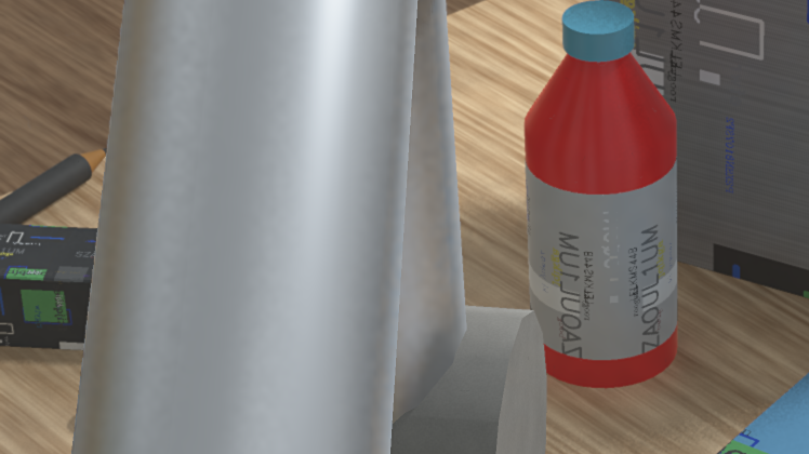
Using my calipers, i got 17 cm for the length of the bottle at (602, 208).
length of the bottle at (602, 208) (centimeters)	17
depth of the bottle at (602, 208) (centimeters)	137
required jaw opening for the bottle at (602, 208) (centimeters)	6
